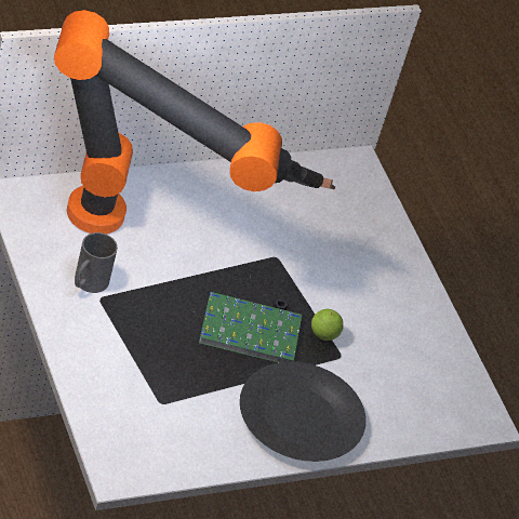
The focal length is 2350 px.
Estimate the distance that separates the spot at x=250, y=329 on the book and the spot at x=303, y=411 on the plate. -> 23 cm.
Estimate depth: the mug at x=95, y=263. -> 493 cm.
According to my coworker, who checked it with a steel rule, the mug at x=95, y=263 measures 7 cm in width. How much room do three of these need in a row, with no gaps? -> 21 cm.
